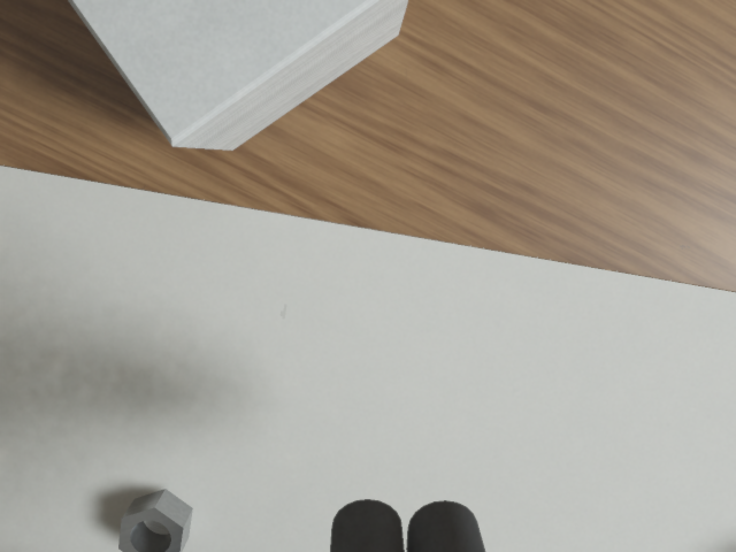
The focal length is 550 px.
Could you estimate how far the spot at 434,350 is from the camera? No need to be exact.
14 centimeters.
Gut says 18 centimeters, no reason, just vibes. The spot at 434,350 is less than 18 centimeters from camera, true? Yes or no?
Yes.
